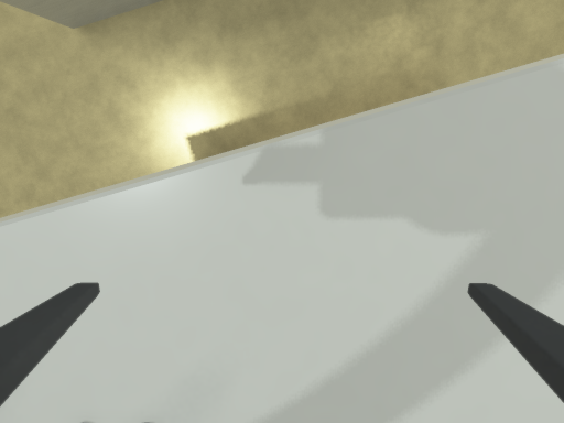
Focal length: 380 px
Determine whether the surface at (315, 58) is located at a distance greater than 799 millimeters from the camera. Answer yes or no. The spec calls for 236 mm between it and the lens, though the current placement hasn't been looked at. yes
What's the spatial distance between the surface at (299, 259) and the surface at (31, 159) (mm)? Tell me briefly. A string stretched from the surface at (299, 259) to the surface at (31, 159) would measure 1108 millimeters.
